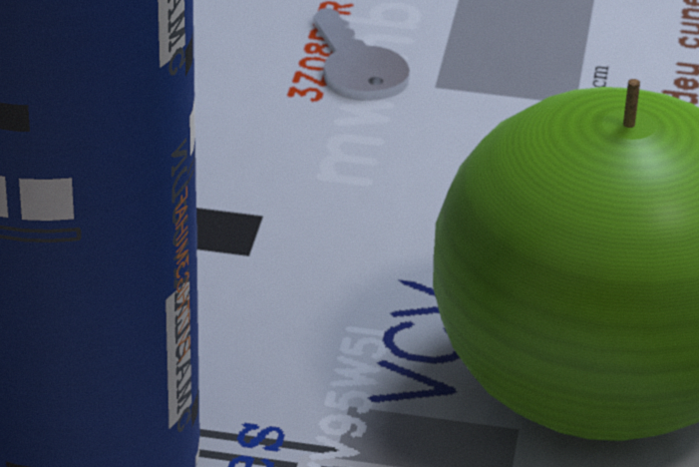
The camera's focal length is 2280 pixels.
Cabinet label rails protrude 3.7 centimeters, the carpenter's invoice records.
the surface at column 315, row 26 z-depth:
62.7 centimeters.
